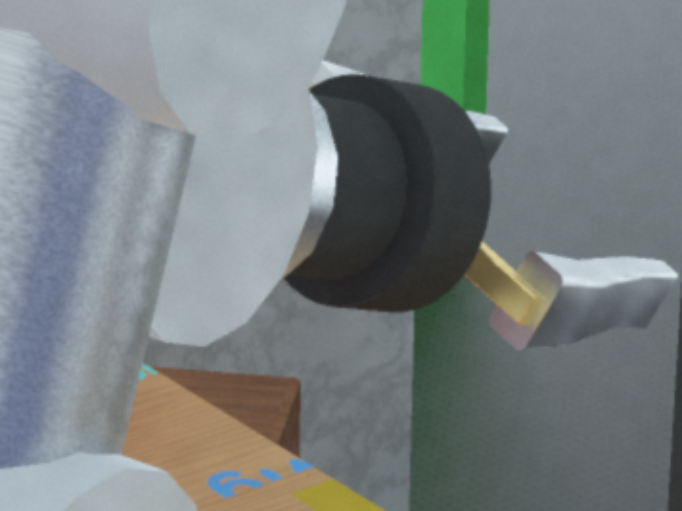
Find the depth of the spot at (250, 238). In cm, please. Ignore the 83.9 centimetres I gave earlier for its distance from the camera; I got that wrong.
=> approximately 95.8 centimetres
